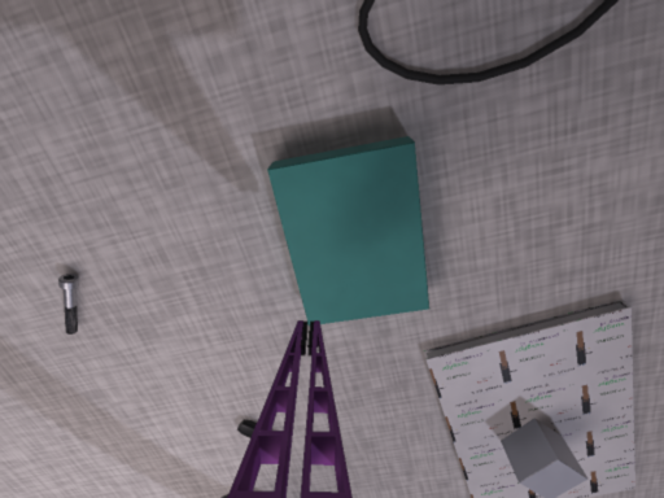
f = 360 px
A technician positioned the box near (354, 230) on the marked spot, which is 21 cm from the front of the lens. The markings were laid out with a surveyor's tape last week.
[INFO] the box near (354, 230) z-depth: 21 cm
